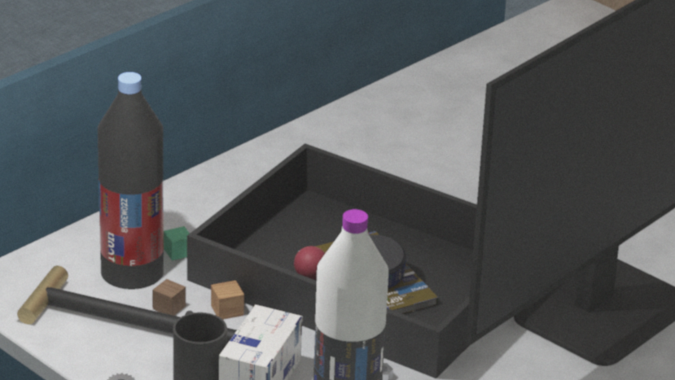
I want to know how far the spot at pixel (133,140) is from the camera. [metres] approximately 3.22 m
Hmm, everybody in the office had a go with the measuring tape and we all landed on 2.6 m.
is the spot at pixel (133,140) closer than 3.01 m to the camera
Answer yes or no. yes
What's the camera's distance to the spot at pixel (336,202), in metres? approximately 2.86 m
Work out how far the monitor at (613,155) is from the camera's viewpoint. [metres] approximately 2.56 m
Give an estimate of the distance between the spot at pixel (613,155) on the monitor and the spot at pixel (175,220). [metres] approximately 0.55 m
